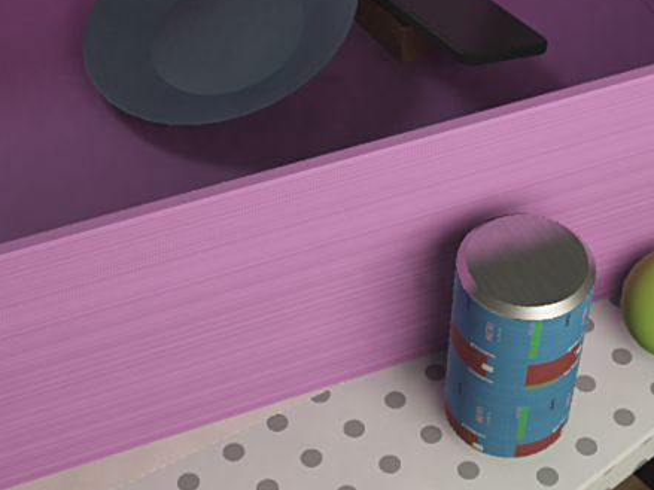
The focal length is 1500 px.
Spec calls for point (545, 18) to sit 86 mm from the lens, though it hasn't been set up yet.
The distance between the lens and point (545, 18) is 1003 mm.
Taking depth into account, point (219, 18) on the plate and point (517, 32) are 196 mm apart.
